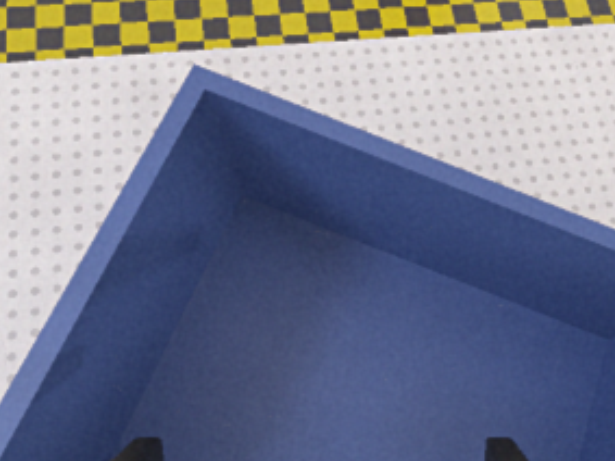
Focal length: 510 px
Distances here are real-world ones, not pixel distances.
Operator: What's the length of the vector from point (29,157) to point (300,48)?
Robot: 13.4 centimeters
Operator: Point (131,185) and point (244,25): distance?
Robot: 95.3 centimeters
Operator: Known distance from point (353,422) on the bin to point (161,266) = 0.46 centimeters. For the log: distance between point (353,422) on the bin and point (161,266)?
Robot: Roughly 9.5 centimeters. The 0.46 centimeters figure must have the wrong number or unit.
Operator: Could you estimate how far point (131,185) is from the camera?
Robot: 15 centimeters
